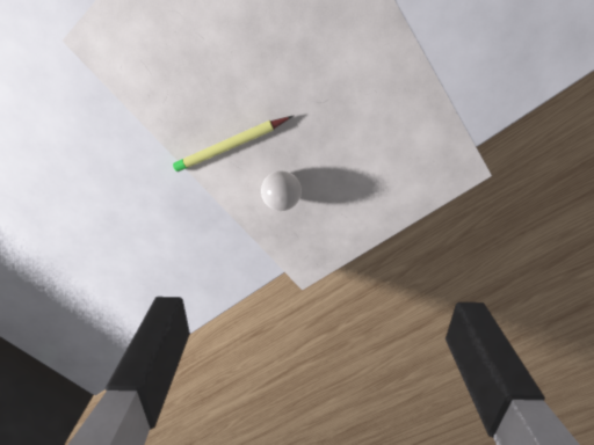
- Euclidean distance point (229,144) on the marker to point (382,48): 173 mm
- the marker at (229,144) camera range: 356 mm
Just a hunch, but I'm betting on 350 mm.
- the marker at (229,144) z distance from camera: 356 mm
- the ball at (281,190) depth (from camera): 346 mm
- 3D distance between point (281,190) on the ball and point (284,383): 1476 mm
